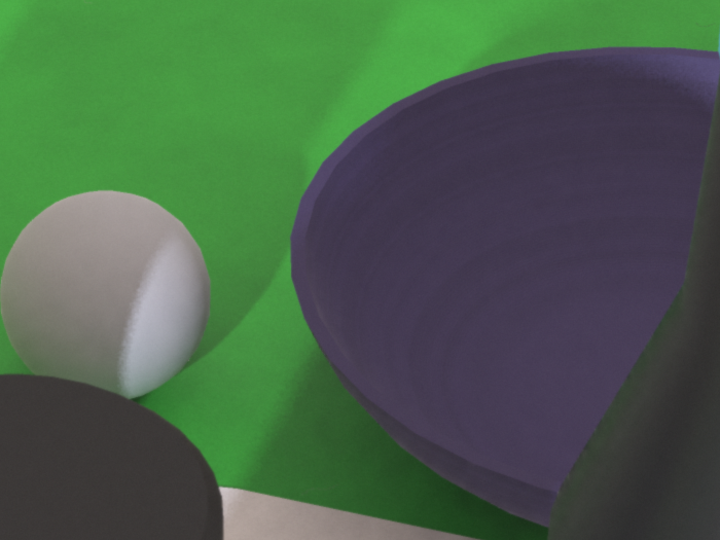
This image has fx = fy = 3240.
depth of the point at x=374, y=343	25.7 inches.
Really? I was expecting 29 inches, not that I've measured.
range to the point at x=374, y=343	25.7 inches.
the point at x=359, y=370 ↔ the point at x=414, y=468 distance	1 inch.
